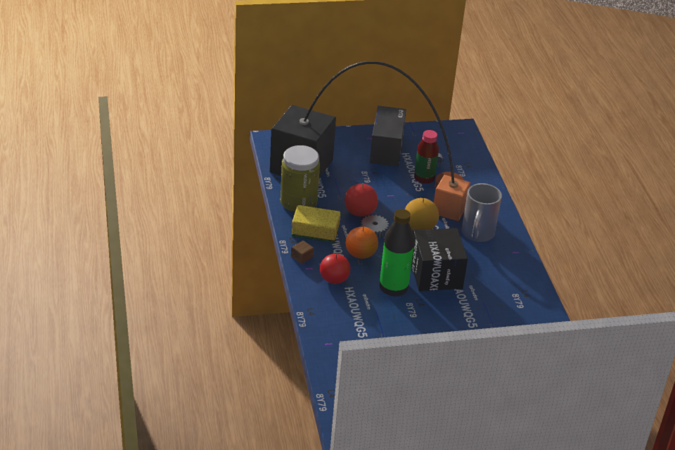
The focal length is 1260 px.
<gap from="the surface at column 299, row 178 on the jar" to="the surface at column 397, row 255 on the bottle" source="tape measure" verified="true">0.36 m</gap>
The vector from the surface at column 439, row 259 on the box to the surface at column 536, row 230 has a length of 1.76 m.
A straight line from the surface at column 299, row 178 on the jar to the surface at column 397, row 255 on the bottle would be 0.36 m long.
